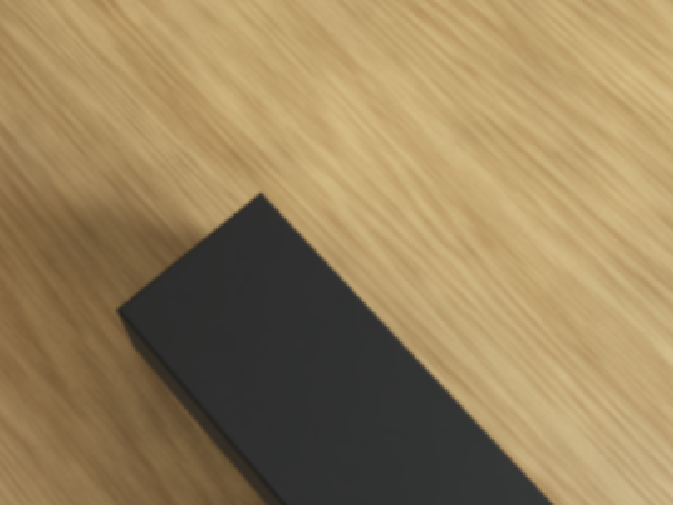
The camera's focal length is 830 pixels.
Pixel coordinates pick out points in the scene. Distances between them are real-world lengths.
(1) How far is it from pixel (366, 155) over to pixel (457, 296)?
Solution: approx. 0.045 m
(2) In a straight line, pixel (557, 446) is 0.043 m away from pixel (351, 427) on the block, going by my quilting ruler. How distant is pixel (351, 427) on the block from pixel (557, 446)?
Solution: 0.043 m
